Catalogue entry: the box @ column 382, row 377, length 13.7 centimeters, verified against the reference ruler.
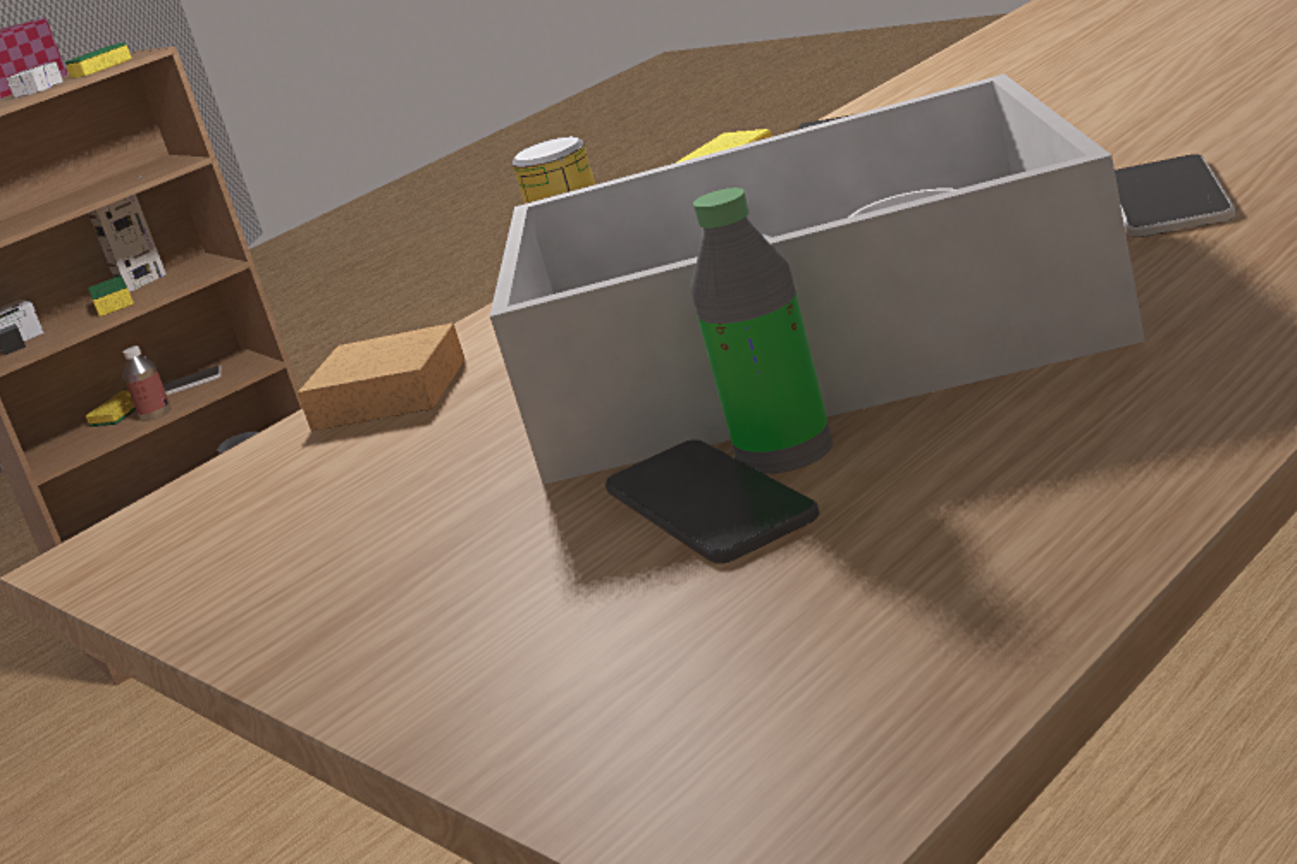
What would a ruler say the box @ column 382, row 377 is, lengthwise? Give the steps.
True size ≈ 13.7 cm (your figure)
No estimate is needed, so the answer is 13.7 cm.
